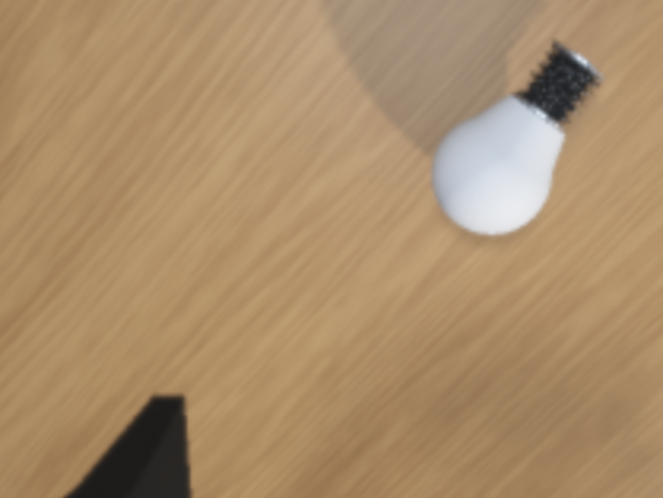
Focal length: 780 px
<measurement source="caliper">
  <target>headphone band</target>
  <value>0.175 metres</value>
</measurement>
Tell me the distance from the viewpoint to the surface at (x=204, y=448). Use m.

0.245

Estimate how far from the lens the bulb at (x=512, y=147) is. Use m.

0.18

